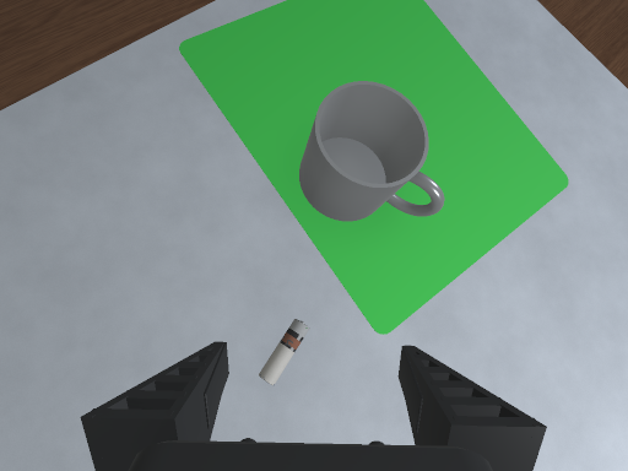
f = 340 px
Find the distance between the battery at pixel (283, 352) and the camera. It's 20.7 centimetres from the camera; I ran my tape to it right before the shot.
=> Depth: 20.7 centimetres.
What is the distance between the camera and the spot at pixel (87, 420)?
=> Depth: 7.6 centimetres.
